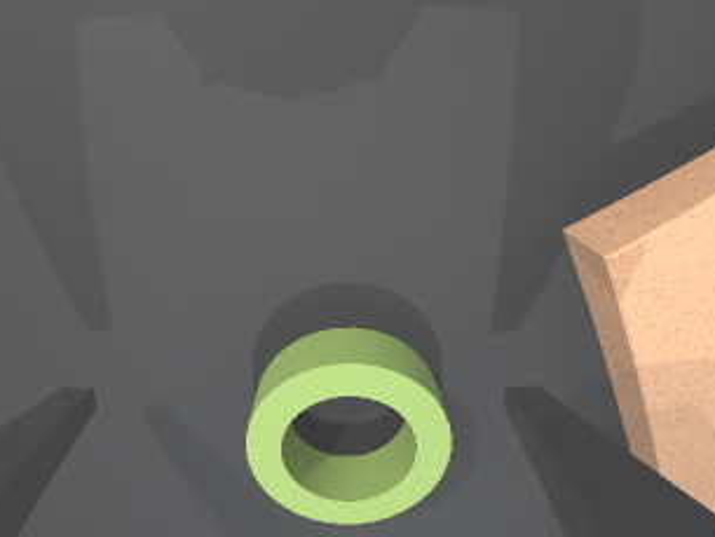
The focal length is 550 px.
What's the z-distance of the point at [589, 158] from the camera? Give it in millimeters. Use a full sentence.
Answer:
Measured from the camera, the point at [589, 158] is 124 millimeters away.
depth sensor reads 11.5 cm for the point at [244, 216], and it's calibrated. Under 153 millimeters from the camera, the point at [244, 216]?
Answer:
yep
